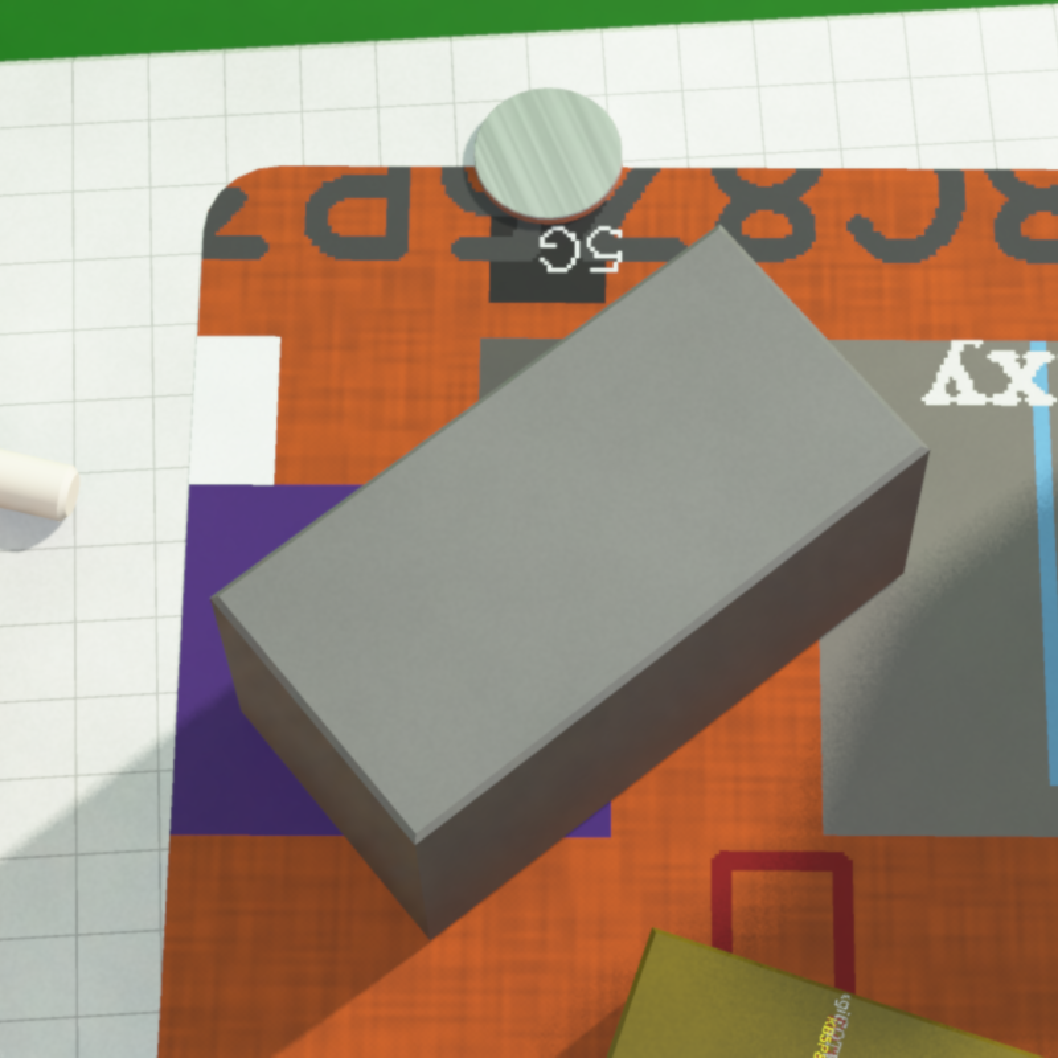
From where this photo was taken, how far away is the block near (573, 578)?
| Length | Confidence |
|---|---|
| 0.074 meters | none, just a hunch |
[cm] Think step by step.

True span ≈ 9.5 cm
Opposite edges: (302, 783), (845, 361)
Span in the image = sqrt((845 - 302)^2 + (783 - 361)^2) = 688 px
Focal length ≈ 3530 px
Distance from the camera = focal length * true span / span in the image = 3530 * 9.5 / 688 = 48.7 cm
